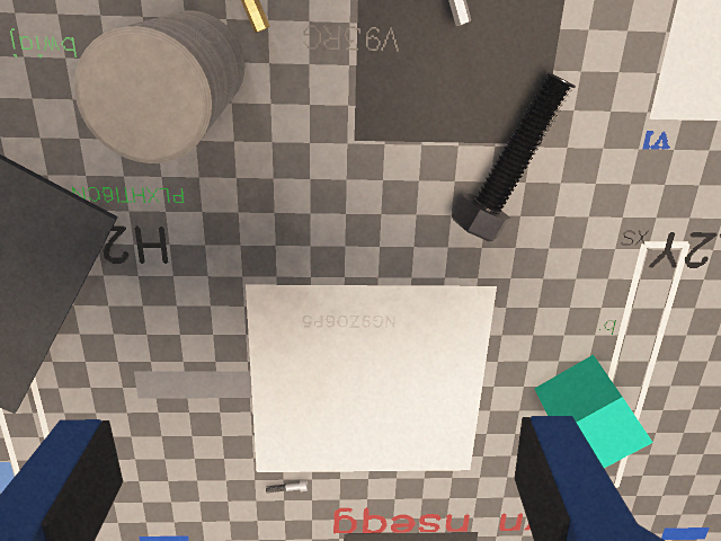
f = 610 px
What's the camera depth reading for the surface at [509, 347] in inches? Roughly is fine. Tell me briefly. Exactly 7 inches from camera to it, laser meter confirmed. 7 inches, as you mentioned.
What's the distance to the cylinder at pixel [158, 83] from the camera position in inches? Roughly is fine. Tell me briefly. 4 inches.
